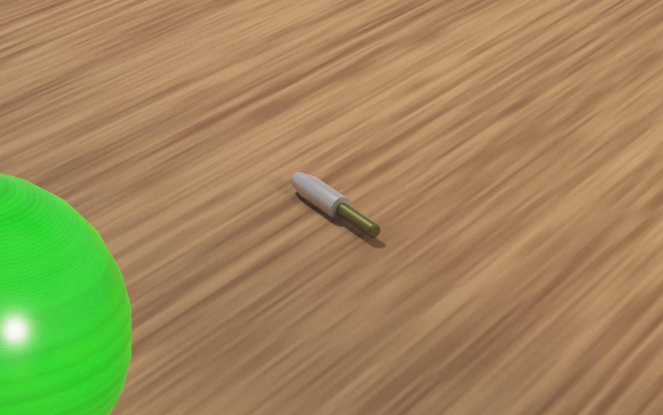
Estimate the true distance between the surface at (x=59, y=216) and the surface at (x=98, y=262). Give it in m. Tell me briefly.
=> approx 0.012 metres
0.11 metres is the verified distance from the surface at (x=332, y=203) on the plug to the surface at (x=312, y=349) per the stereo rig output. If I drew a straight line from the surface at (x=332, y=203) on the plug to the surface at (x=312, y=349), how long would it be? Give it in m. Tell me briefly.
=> Straight line: 0.11 metres.
